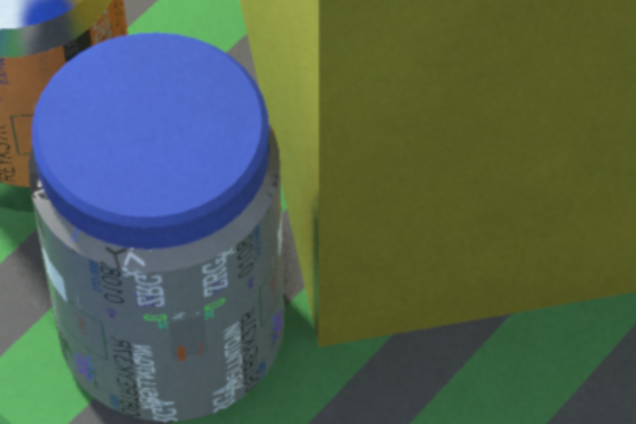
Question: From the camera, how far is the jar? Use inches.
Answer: 24.7

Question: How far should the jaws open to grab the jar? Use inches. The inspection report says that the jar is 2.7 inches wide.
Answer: 2.7

